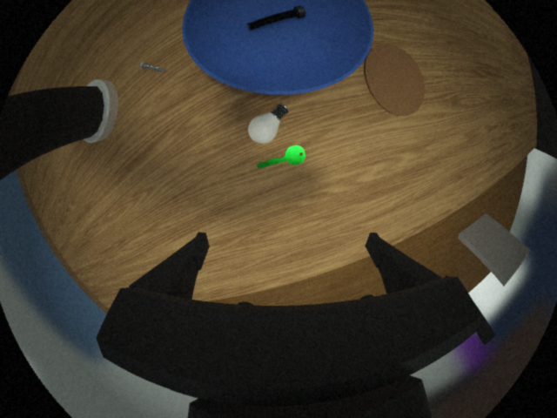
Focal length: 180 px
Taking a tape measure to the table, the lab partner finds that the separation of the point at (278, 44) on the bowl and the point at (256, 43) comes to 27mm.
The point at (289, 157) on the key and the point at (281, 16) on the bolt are 190mm apart.
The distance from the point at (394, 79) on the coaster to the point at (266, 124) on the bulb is 200mm.
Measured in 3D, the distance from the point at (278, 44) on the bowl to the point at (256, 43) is 27mm.
